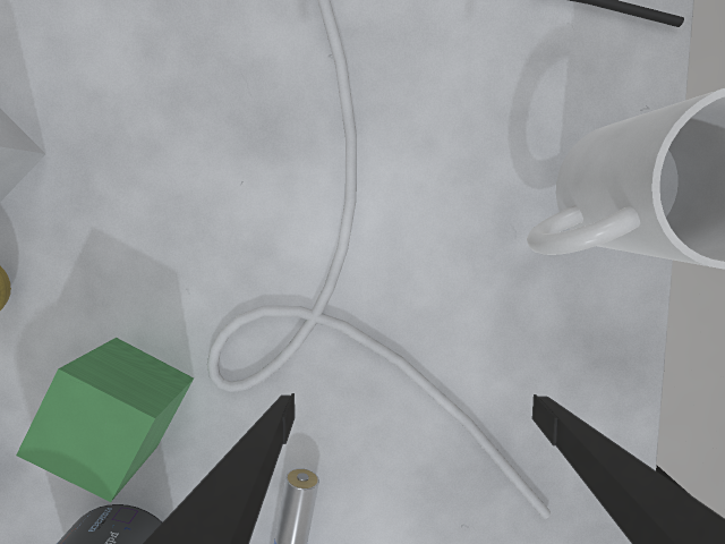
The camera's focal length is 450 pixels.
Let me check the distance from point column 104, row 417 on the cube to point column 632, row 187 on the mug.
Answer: Around 0.269 meters, point to point.
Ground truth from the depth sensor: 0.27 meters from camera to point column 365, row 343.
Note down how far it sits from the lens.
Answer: It's 0.27 meters, as stated.
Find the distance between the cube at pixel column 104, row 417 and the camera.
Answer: It's 0.227 meters away.
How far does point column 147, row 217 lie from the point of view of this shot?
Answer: 0.265 meters from the camera.
